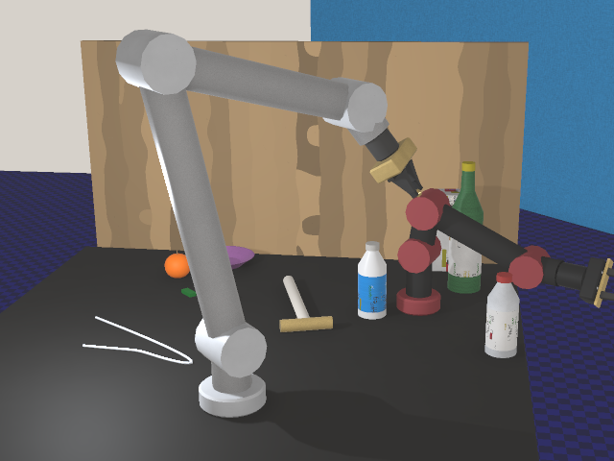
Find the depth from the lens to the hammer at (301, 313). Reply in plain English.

1.98 m, roughly.

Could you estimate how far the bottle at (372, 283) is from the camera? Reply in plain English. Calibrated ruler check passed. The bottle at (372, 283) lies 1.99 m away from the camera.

The answer is 1.99 m.

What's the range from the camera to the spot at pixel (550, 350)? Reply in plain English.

3.82 m.

